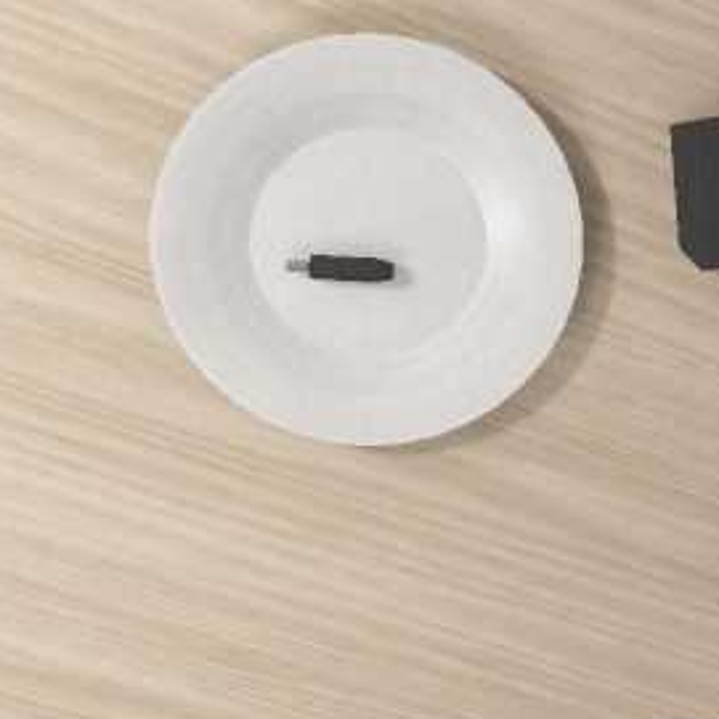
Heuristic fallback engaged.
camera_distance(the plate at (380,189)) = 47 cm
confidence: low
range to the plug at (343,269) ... 37 cm.
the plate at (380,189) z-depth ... 36.5 cm.
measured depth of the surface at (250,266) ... 38.3 cm.
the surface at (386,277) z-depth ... 37.2 cm.
